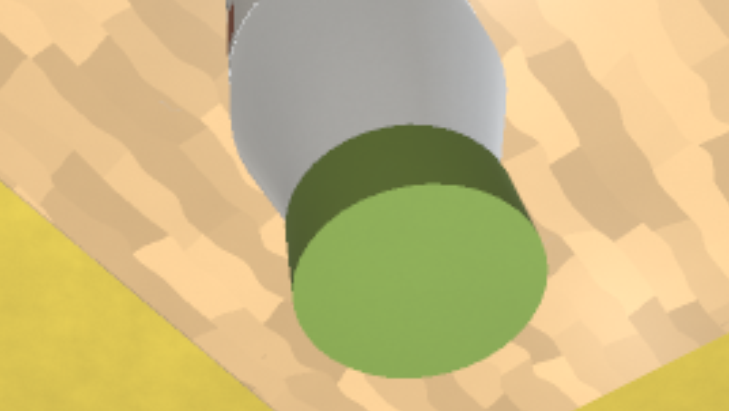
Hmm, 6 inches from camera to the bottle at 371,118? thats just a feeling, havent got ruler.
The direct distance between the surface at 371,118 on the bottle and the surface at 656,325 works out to 9 inches.
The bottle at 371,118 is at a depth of 5 inches.
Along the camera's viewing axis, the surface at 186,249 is 11 inches out.
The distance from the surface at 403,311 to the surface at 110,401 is 47 inches.
